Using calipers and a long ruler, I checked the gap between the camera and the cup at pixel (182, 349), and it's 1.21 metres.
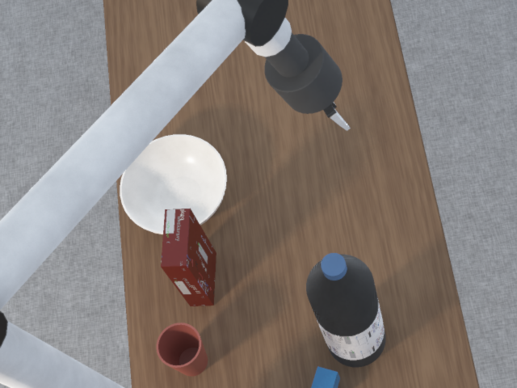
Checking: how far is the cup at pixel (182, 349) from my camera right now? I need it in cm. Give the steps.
Distance from the camera = 121.0 cm (from the question)
No estimate is needed, so the answer is 121.0 cm.
